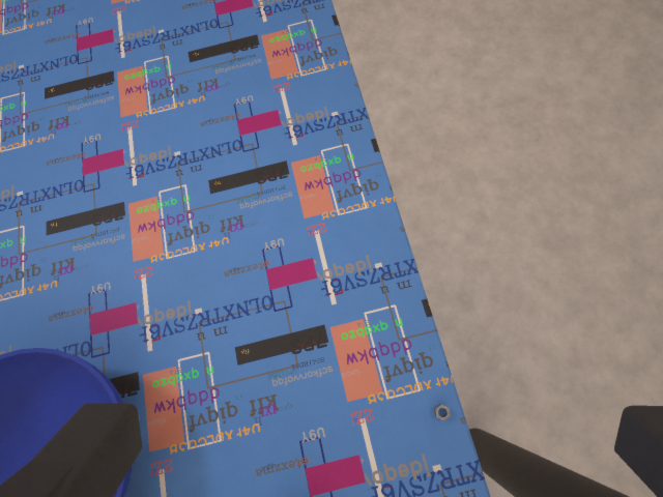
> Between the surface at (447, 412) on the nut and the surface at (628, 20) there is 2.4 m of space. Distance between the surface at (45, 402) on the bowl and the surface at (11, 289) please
~0.135 m.
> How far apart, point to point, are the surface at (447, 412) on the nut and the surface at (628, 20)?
2.4 m.
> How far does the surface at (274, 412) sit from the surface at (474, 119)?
~1.778 m.
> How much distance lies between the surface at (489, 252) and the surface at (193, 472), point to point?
~1.499 m.
